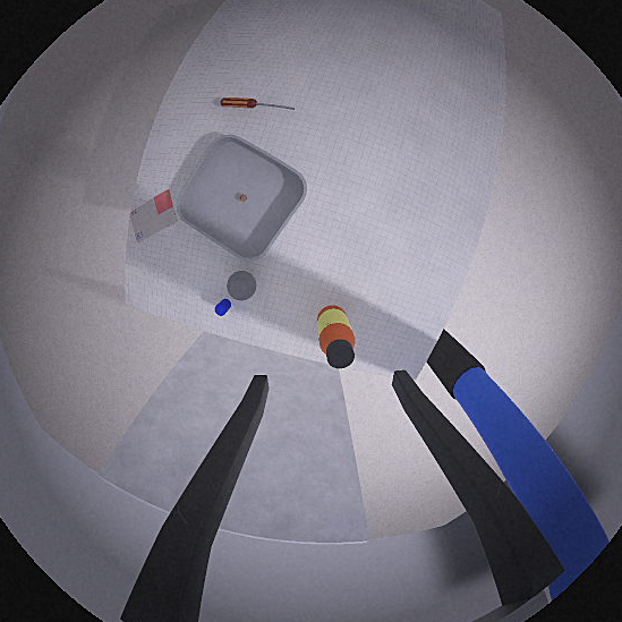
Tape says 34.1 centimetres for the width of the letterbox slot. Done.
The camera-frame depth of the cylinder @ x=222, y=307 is 30.5 centimetres.
